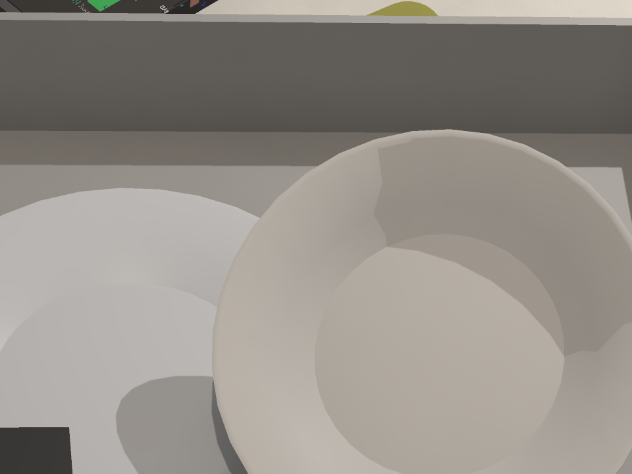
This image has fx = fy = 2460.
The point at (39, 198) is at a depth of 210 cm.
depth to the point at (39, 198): 210 cm.
